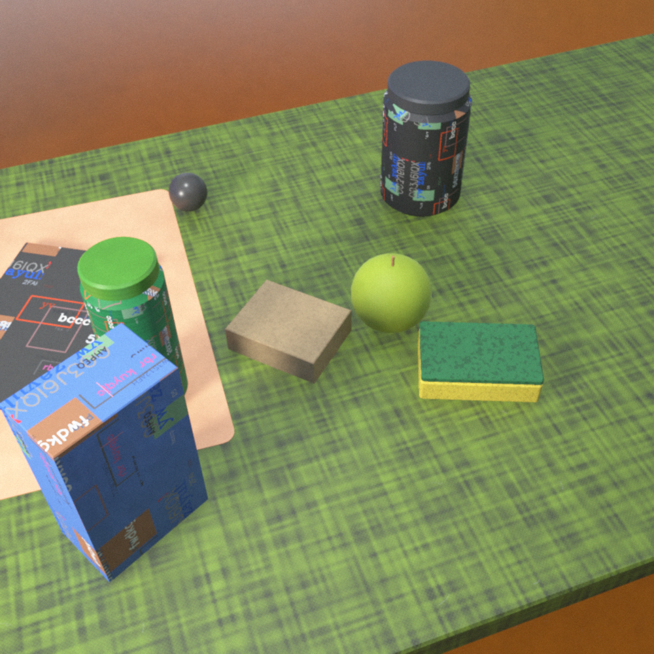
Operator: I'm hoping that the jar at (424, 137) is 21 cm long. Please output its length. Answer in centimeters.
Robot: It's 15cm long.
